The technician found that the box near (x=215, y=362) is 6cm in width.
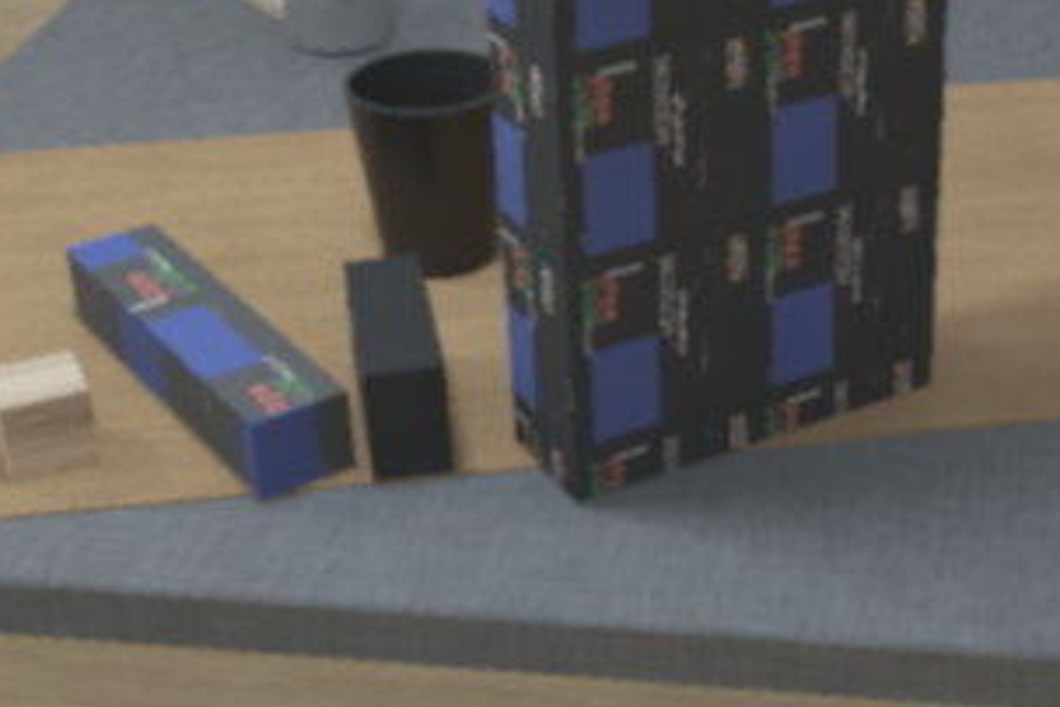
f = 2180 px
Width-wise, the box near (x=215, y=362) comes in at 6cm.
